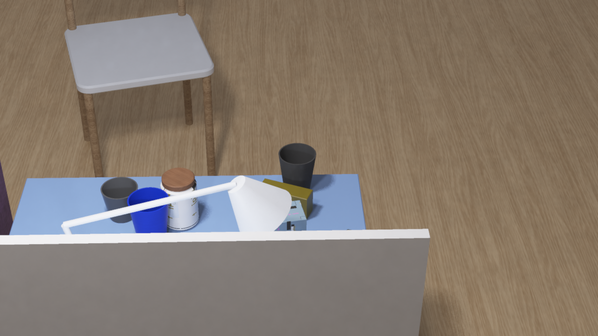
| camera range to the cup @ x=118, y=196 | 2.21 m. |
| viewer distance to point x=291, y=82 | 3.94 m. |
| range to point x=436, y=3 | 4.53 m. |
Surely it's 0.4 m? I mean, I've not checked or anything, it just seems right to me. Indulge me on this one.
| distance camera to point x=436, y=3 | 4.53 m. |
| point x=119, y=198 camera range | 2.13 m. |
